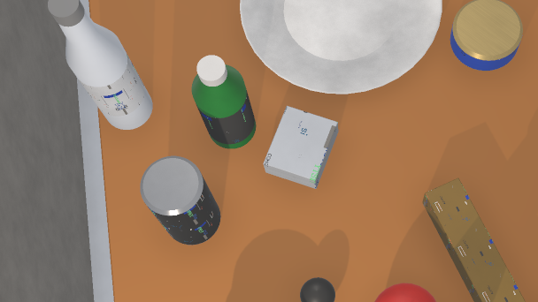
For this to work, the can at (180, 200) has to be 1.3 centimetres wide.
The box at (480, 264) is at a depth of 89.9 centimetres.
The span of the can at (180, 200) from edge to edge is 6.4 centimetres.
